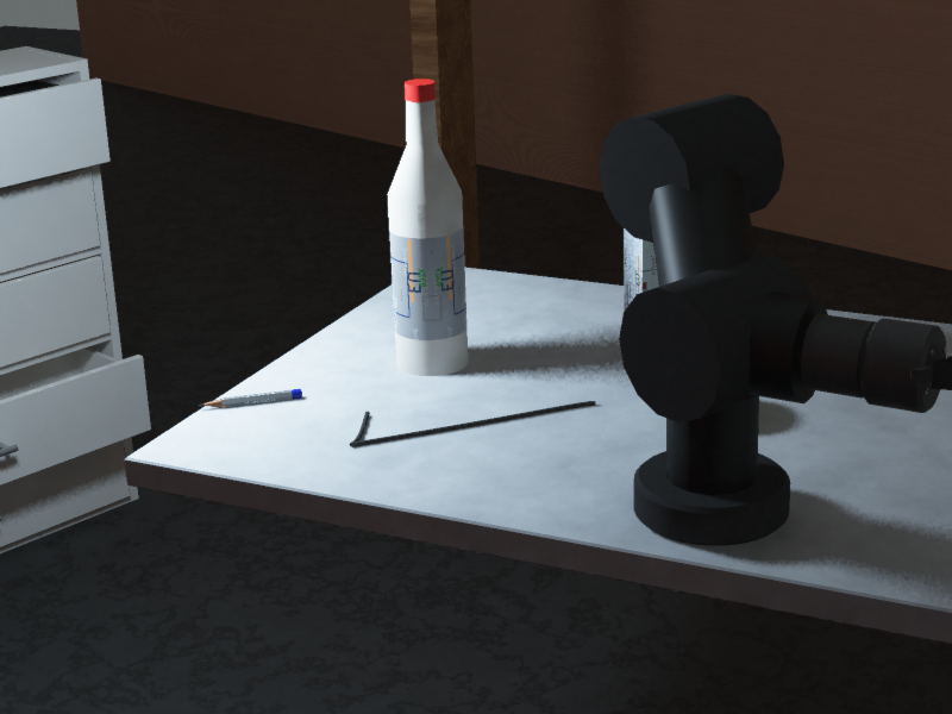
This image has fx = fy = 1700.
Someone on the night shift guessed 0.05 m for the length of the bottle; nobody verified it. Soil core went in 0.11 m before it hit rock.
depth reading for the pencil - 1.71 m.
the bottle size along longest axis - 0.31 m.
